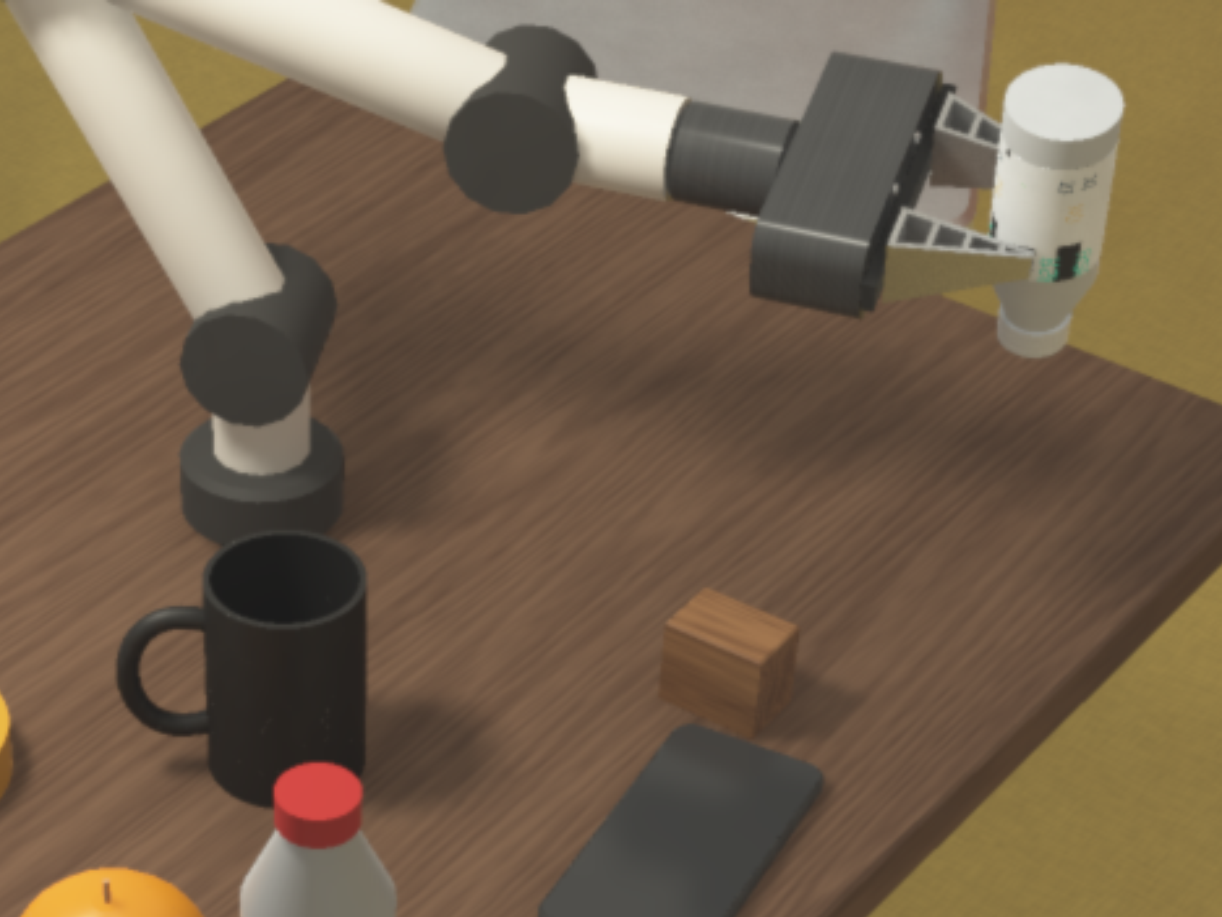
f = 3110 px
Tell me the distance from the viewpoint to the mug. Estimated at 1.25 m.
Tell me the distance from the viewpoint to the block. Estimated at 1.31 m.
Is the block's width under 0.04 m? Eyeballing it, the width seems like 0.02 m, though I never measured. no
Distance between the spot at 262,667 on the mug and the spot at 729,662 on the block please Roughly 0.21 m.
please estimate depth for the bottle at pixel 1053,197 Around 1.24 m.
